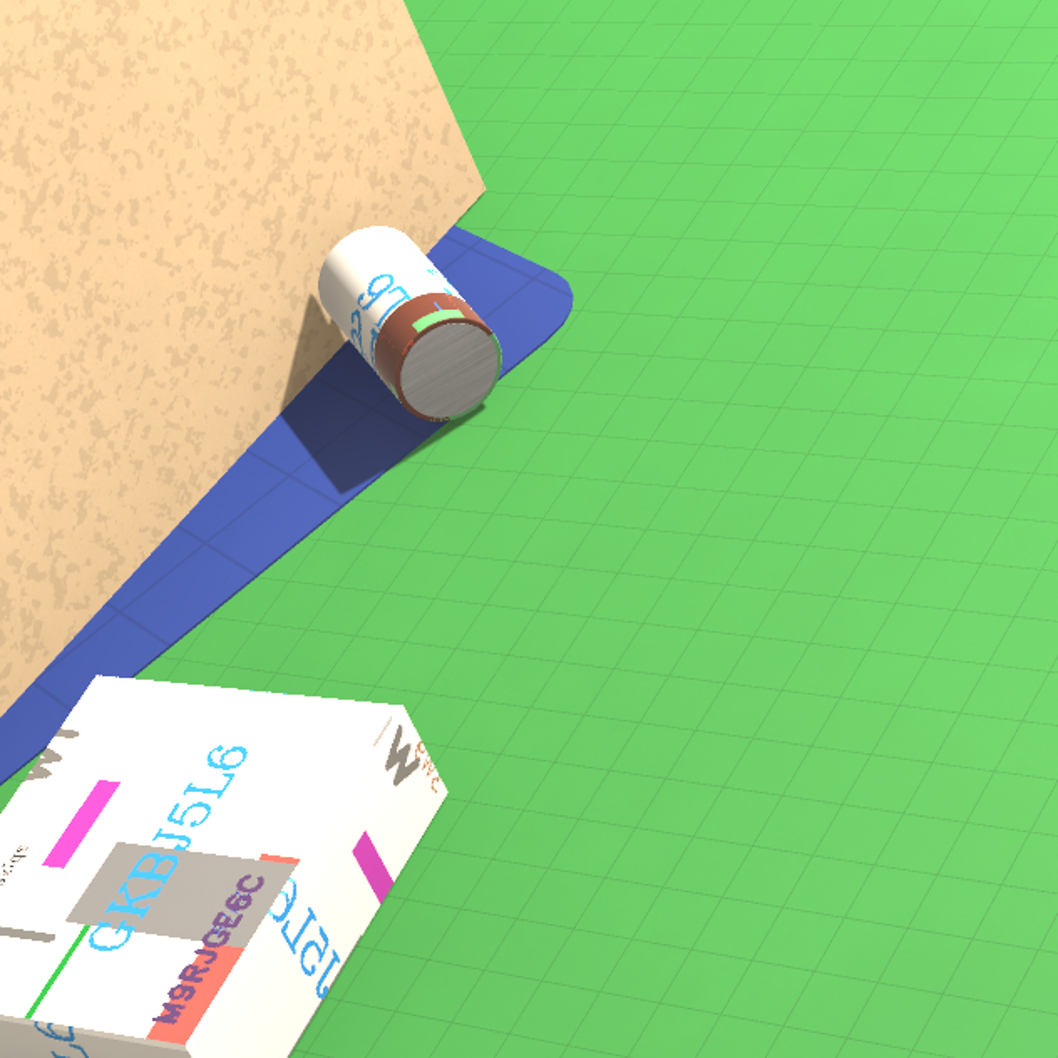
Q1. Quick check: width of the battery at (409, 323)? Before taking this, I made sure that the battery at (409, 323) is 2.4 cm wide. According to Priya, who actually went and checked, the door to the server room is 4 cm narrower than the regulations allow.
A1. 2.4 cm

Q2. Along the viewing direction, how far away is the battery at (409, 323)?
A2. 79.7 cm

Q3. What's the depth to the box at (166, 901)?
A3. 69.2 cm

